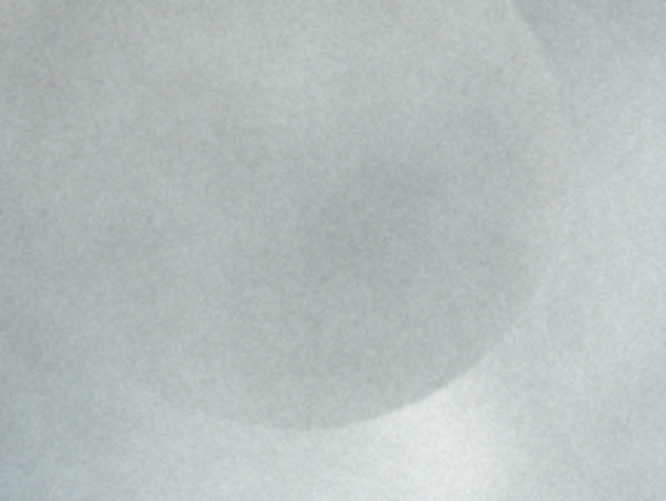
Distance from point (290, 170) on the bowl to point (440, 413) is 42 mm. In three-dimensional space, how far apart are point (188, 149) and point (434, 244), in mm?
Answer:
About 38 mm.
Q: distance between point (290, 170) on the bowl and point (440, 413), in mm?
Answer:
42 mm.
